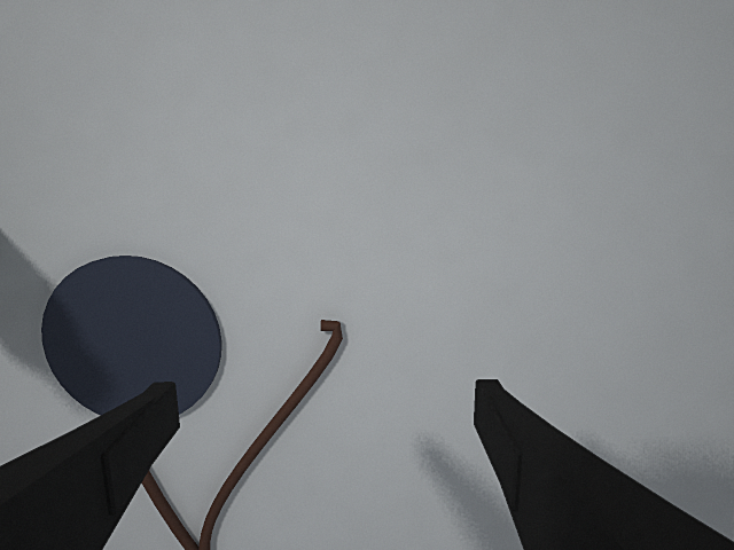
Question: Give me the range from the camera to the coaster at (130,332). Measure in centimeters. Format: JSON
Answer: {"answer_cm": 23.3}

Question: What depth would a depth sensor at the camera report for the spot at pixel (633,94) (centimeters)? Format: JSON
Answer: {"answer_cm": 21.4}

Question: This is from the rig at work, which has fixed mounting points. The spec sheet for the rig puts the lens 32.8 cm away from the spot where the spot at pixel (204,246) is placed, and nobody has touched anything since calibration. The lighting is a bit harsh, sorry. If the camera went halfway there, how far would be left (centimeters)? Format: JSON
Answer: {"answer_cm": 16.4}

